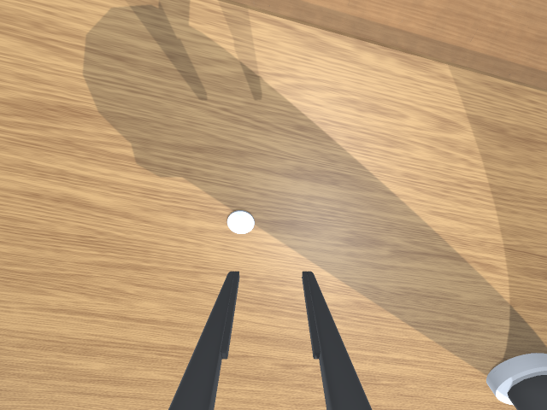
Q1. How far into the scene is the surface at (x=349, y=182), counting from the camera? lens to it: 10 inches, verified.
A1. 10 inches

